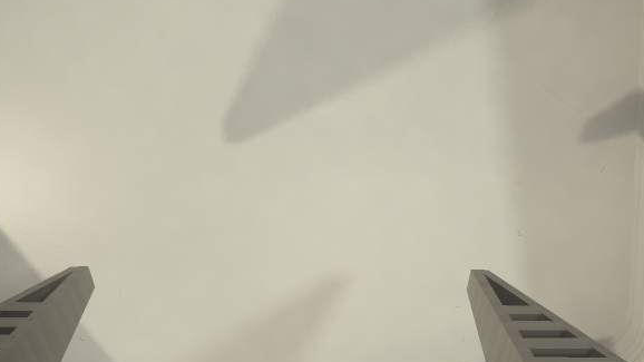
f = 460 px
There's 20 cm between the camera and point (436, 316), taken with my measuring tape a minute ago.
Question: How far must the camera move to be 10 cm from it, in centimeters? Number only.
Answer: 10

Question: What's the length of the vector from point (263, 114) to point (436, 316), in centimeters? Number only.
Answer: 11.7

